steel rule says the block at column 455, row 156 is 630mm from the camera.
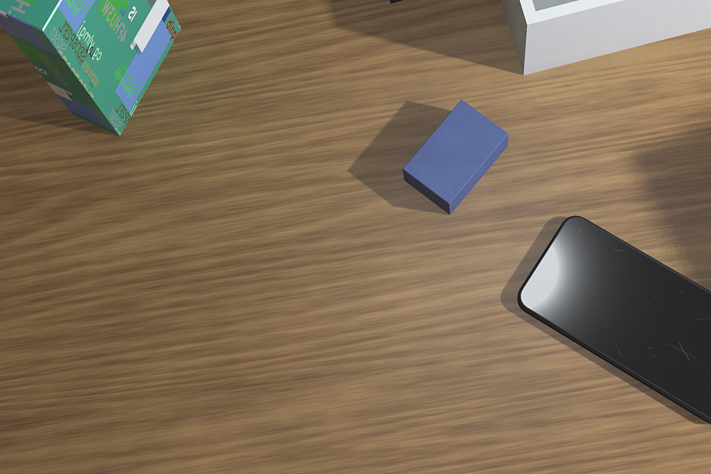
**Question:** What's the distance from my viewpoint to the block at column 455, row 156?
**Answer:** 630mm from the camera.

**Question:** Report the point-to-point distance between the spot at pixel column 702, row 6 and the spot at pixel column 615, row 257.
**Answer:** I get 126mm.

